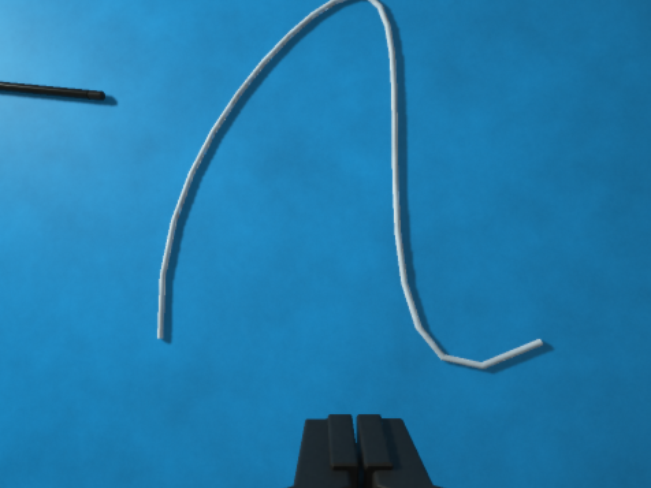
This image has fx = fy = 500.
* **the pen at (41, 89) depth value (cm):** 39.2
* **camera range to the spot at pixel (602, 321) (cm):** 32.3
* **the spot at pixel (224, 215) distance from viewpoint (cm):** 36.6
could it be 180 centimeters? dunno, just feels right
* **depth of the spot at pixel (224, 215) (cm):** 36.6
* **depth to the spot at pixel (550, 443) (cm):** 31.9
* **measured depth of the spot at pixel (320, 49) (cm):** 37.1
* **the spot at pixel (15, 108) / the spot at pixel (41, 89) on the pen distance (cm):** 3.1
